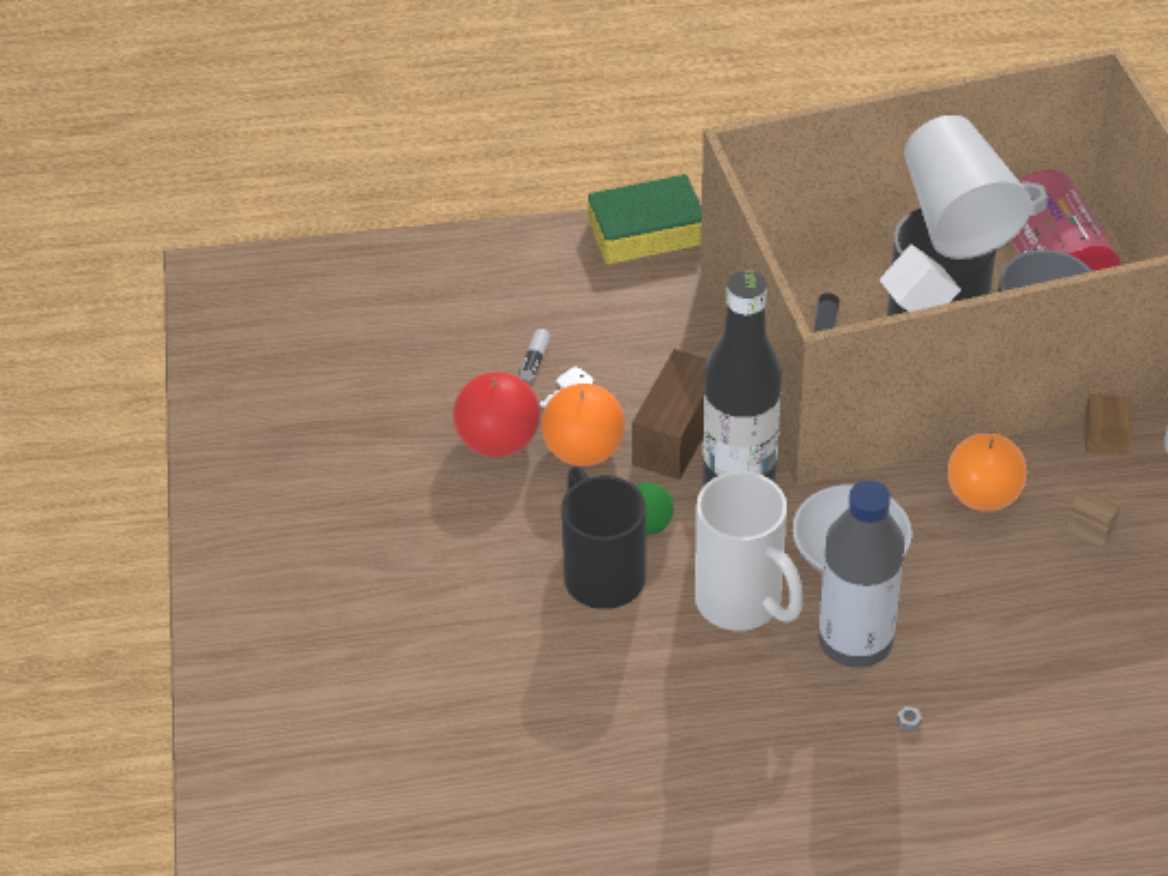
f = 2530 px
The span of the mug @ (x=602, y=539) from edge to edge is 0.06 m.
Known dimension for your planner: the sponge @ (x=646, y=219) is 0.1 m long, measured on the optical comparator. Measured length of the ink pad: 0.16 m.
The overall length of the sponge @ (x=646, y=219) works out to 0.1 m.
